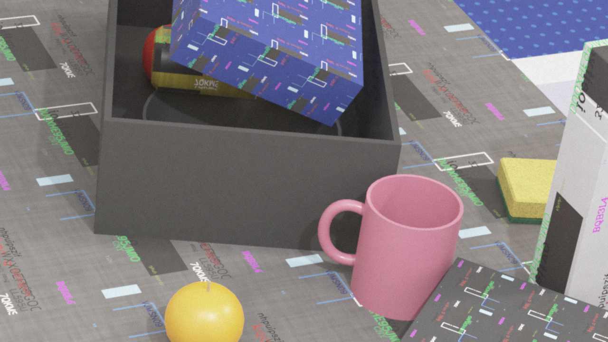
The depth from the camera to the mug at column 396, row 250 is 1.72 meters.
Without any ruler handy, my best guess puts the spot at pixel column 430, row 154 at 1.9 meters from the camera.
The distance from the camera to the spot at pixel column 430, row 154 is 1.99 meters.
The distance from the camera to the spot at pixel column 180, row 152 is 1.76 meters.
